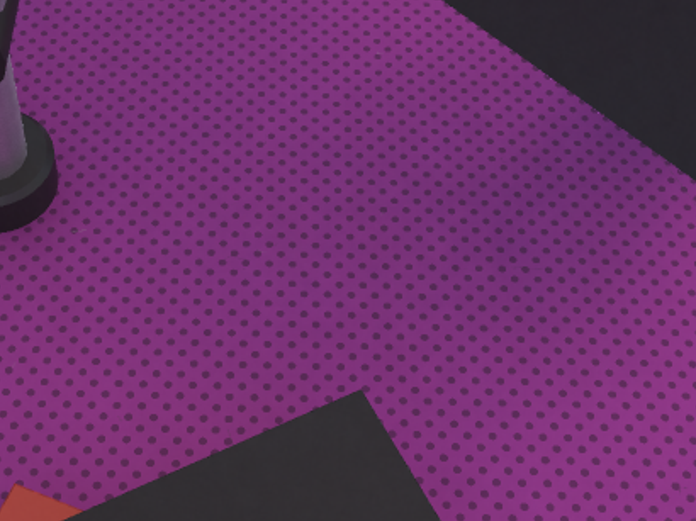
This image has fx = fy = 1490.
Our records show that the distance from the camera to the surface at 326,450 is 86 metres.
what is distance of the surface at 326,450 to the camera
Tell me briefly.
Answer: 86 metres can't be right. It looks like about 0.742 metres.
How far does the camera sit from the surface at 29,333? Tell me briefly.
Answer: Roughly 0.867 metres from the viewpoint.
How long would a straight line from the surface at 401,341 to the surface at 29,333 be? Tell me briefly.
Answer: Looks like 0.218 metres.
